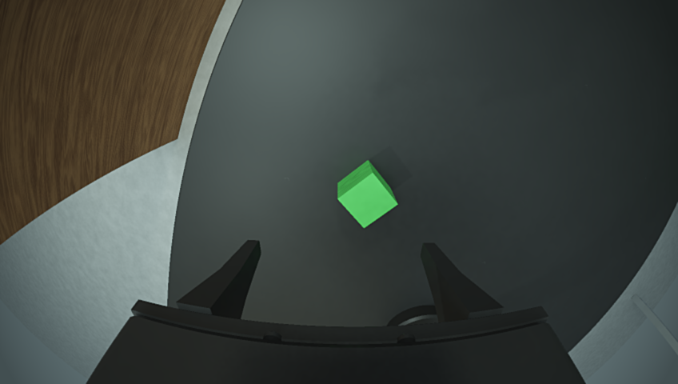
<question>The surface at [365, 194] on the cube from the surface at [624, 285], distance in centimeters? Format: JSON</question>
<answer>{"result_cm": 64.4}</answer>
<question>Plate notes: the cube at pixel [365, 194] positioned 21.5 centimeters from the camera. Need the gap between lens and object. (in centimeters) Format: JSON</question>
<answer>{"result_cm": 21.5}</answer>
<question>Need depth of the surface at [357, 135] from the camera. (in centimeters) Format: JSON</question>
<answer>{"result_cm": 23.1}</answer>
